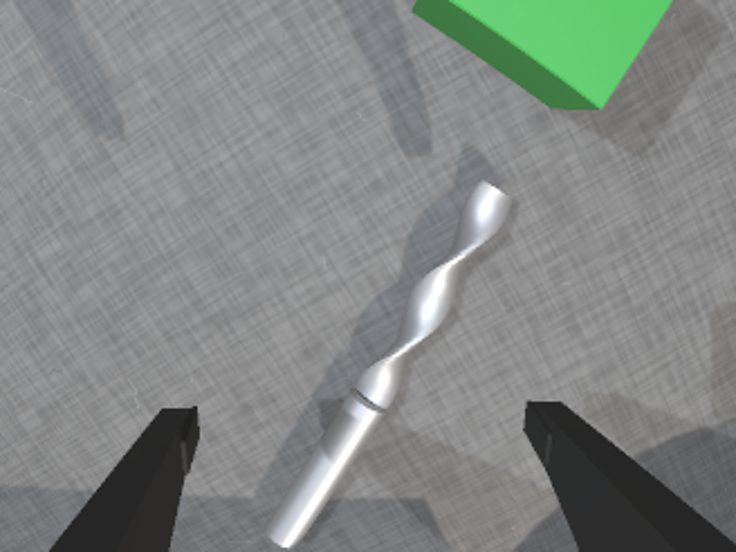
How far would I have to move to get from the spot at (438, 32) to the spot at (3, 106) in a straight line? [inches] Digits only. 4.7
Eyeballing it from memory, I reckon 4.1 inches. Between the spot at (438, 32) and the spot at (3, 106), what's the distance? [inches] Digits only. 4.7
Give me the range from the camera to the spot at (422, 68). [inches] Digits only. 7.2
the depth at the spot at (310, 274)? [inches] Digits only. 7.7
